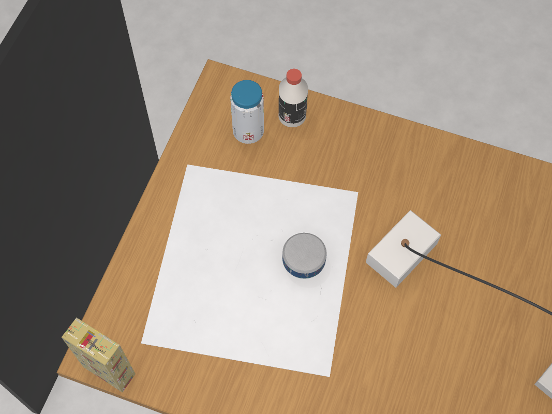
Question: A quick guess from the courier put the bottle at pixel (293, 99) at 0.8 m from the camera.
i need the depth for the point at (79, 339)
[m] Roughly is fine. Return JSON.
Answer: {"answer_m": 1.4}

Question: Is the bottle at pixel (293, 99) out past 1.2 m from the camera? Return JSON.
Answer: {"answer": true}

